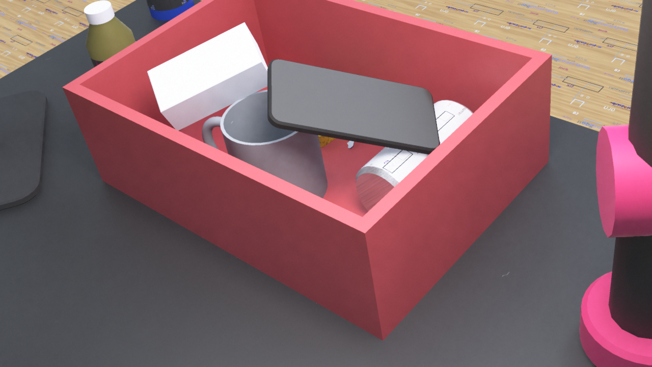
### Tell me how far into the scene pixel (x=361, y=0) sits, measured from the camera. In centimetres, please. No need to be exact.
About 251 centimeters.

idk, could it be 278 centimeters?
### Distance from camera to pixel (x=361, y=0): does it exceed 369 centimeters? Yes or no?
No

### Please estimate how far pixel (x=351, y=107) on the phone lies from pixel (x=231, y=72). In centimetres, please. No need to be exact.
Just about 12 centimeters.

